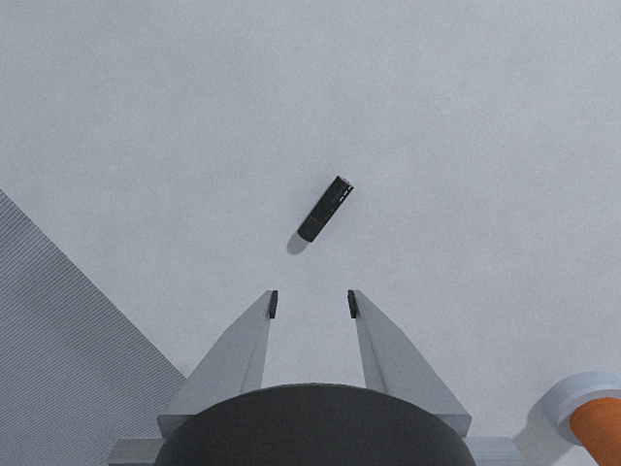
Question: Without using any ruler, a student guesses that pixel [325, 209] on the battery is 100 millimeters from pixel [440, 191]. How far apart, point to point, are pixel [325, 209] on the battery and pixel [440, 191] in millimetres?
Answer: 106

